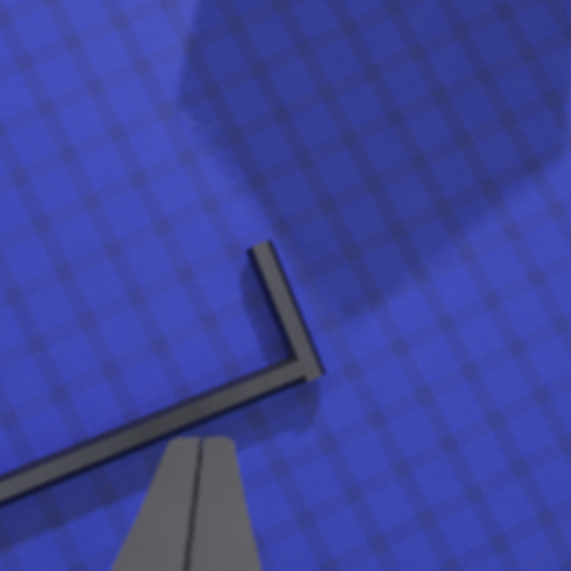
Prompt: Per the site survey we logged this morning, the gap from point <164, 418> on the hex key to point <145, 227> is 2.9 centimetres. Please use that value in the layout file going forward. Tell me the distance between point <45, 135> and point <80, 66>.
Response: Straight line: 1.2 centimetres.

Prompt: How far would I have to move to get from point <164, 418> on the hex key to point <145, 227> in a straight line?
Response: Straight line: 2.9 centimetres.

